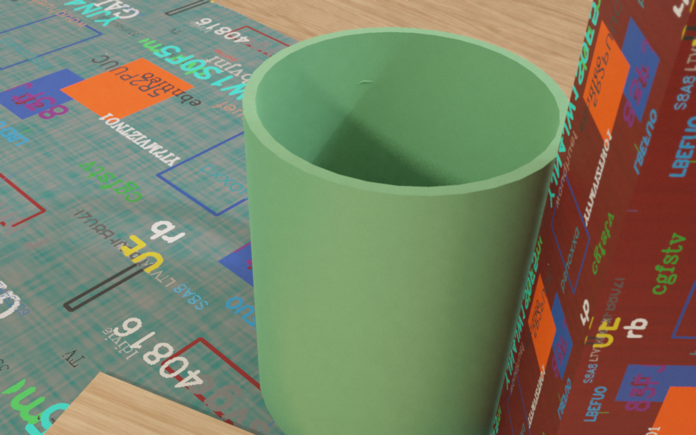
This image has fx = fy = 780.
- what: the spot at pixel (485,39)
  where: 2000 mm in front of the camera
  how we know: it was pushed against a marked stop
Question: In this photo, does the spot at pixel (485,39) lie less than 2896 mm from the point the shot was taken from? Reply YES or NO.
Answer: YES

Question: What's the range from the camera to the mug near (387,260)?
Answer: The depth is 167 mm.

